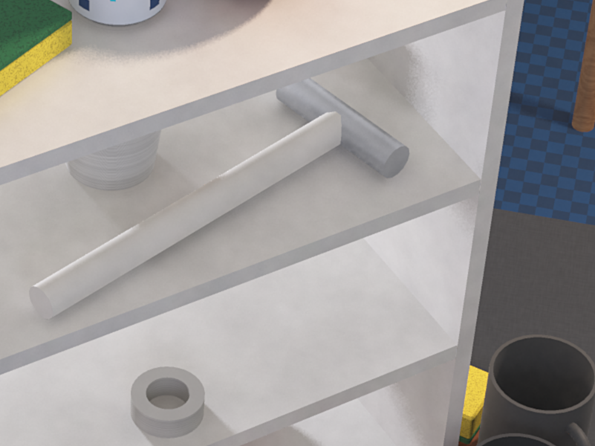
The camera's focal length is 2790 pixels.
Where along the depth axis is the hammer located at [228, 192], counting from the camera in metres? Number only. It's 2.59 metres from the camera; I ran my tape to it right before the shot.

2.59

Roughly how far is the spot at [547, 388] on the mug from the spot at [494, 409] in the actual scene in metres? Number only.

0.11

